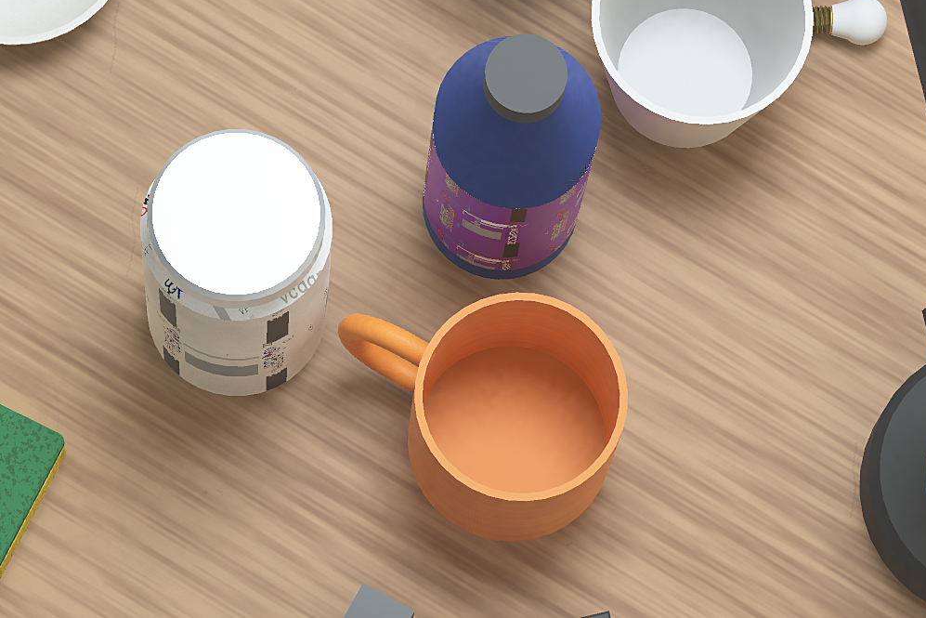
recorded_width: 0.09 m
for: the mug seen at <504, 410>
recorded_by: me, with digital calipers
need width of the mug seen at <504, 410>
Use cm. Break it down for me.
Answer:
Physical size ≈ 9.0 cm (as stated)
No estimate is needed, so the answer is 9.0 cm.
